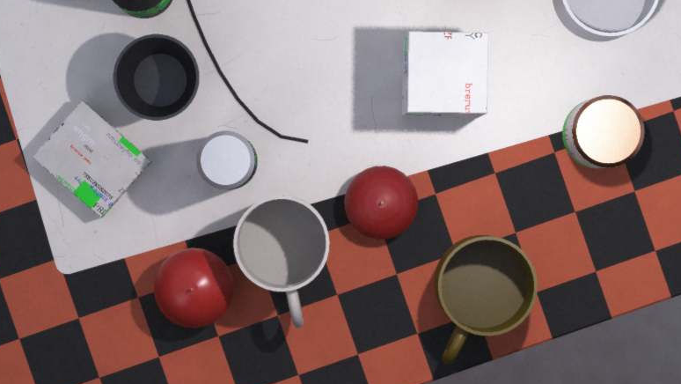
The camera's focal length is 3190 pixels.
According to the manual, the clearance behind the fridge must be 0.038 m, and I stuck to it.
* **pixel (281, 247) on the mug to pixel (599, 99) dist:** 0.34 m
